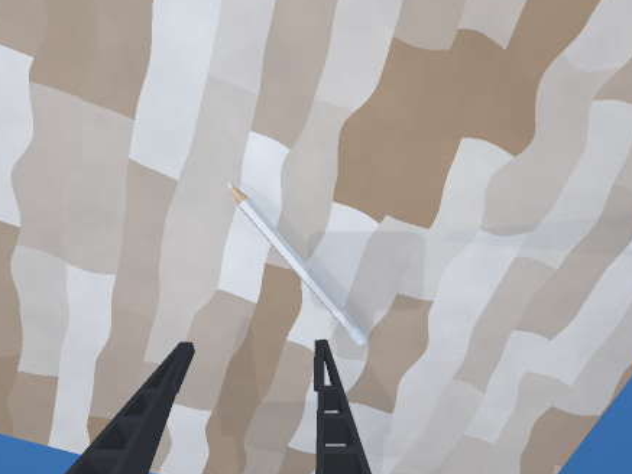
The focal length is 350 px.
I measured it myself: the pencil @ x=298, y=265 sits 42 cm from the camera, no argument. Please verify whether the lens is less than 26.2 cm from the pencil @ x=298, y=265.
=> No.
